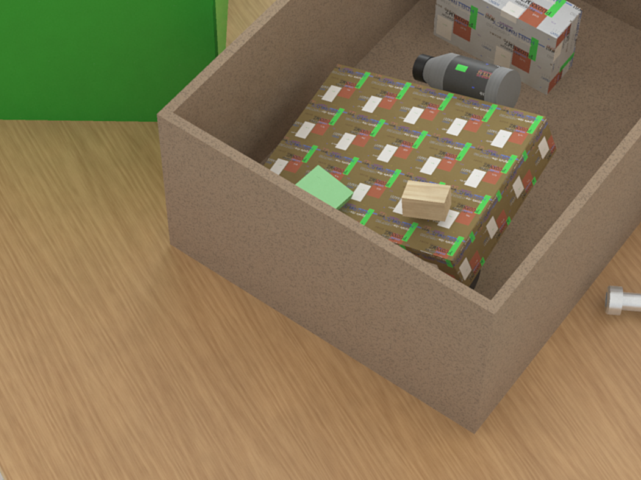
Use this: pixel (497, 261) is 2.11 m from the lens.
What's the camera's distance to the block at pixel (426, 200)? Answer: 1.91 m
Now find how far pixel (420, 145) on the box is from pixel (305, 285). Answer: 0.22 m
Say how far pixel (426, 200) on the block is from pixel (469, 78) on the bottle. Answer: 0.2 m
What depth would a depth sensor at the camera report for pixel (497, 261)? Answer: 2.11 m
